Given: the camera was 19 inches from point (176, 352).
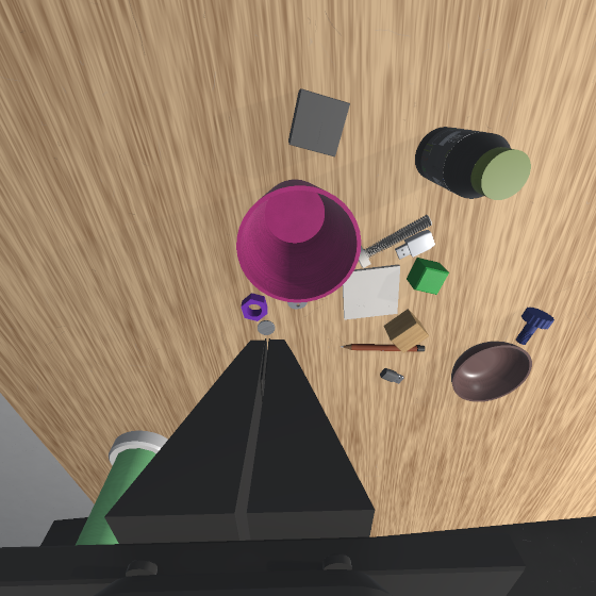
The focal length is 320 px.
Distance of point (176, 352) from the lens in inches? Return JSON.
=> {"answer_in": 19}
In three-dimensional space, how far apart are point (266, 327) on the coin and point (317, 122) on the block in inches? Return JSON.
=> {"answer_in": 10.7}
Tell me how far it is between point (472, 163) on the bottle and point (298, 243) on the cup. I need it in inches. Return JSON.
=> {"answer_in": 7.8}
